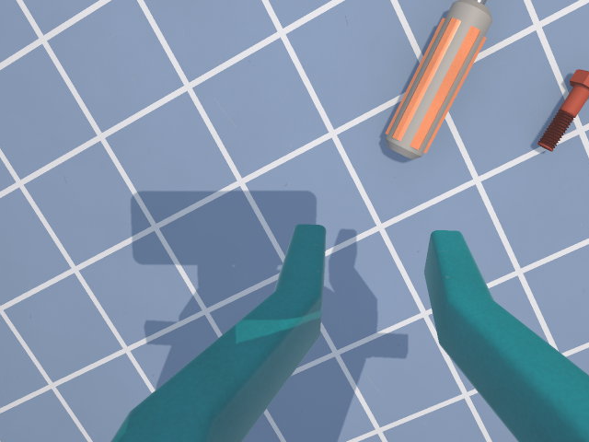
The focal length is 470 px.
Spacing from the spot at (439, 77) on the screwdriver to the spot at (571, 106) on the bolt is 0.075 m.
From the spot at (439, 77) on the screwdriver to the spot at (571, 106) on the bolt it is 0.075 m.
